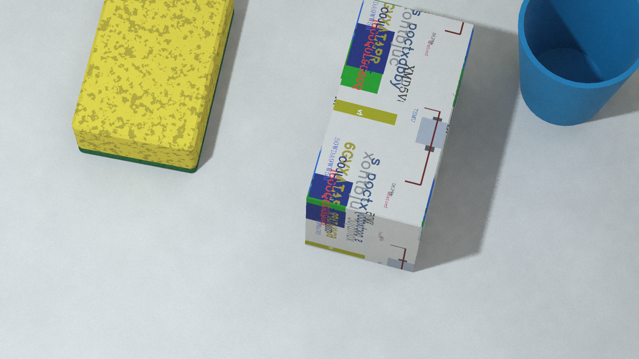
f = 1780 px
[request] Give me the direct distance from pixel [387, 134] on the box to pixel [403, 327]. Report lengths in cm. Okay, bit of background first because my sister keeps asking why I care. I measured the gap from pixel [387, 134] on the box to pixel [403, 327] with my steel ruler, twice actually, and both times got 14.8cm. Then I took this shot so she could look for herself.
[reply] 14.8cm.
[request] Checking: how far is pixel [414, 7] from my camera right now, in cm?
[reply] 135.2cm.
